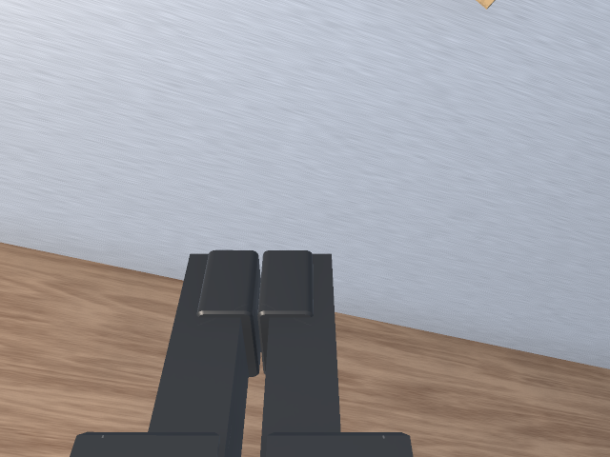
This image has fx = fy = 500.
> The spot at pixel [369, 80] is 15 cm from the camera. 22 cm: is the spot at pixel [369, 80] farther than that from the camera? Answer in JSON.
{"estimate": false}
